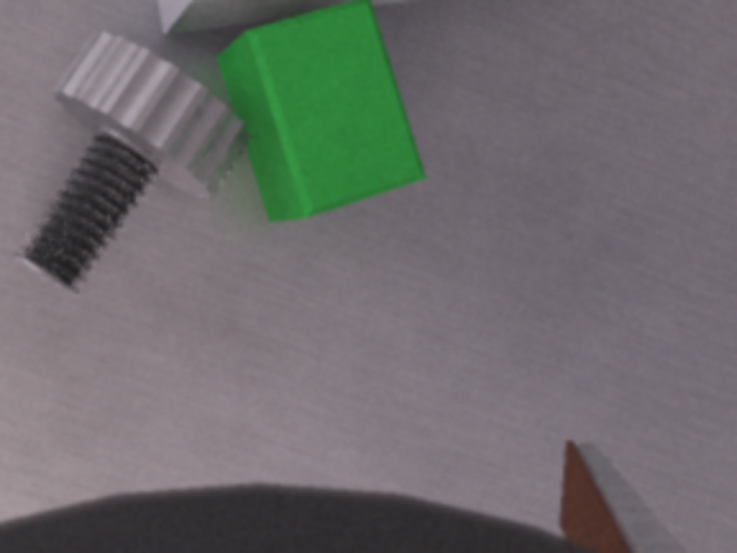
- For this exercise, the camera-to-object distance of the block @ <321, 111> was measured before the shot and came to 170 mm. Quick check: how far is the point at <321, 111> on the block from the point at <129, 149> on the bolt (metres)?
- 0.029 m.
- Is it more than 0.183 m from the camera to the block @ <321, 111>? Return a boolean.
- False
